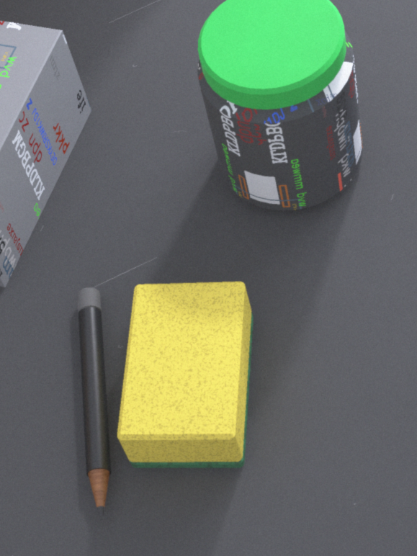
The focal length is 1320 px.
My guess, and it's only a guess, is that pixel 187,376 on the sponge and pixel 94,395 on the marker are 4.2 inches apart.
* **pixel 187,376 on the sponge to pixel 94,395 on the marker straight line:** 2.2 inches.
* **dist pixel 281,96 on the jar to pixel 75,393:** 7.2 inches.
